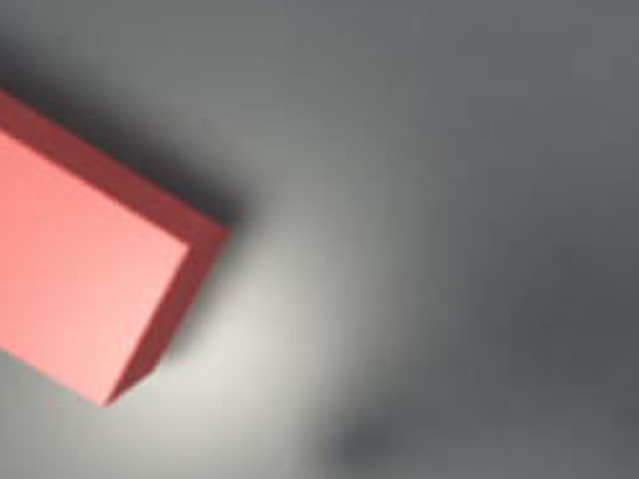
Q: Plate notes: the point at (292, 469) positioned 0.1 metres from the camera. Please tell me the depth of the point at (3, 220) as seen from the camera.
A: 0.09 metres
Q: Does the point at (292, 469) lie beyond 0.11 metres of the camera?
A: no
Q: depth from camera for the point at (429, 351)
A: 0.09 metres
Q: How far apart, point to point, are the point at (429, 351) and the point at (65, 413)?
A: 0.06 metres
